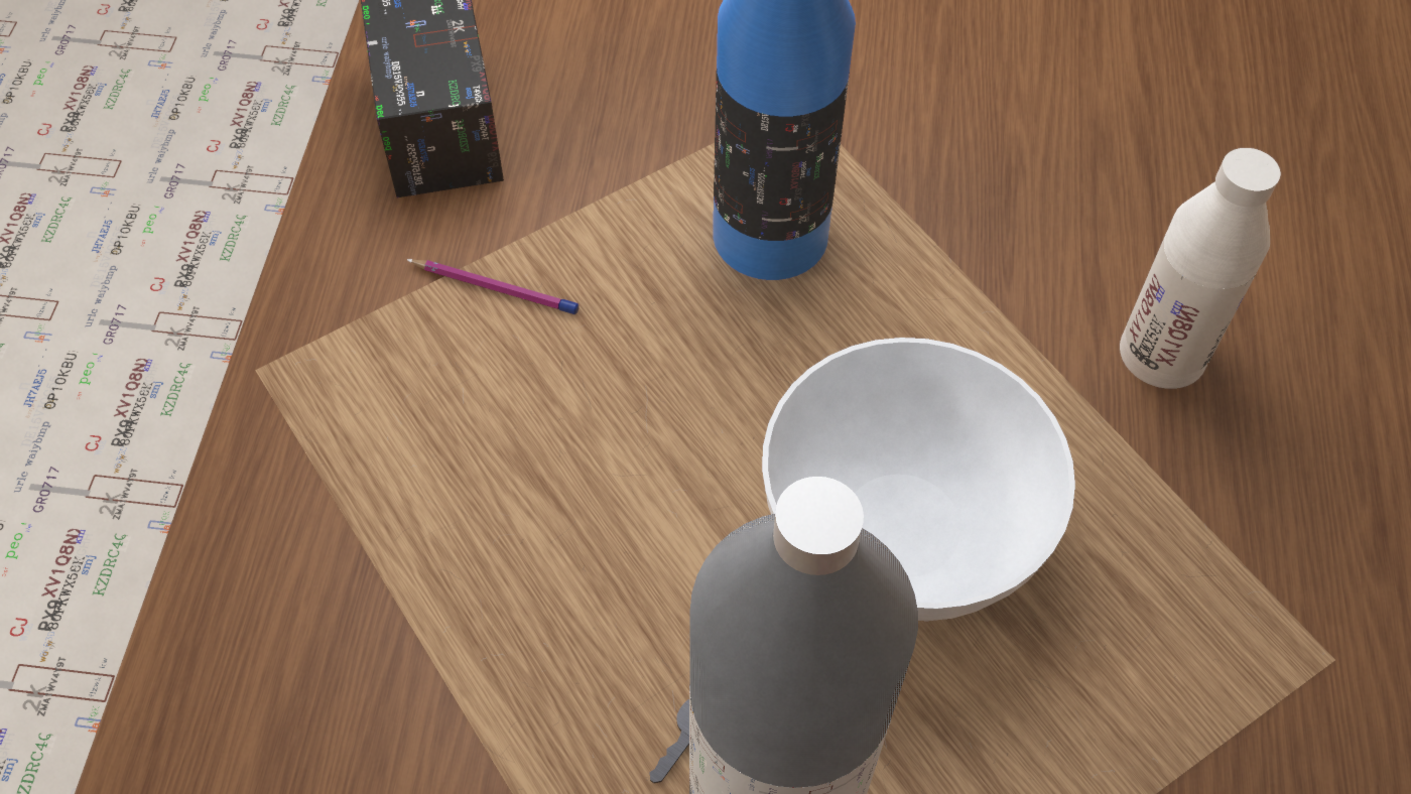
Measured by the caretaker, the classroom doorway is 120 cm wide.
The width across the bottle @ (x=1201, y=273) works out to 5.3 cm.
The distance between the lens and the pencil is 93 cm.
